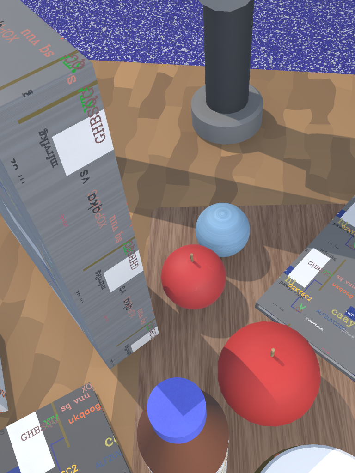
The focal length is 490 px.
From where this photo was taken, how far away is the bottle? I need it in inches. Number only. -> 9.5
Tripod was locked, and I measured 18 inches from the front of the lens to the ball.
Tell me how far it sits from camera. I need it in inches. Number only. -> 18
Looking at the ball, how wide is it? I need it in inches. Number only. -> 2.1
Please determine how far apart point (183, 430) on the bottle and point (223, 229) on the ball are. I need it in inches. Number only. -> 9.5
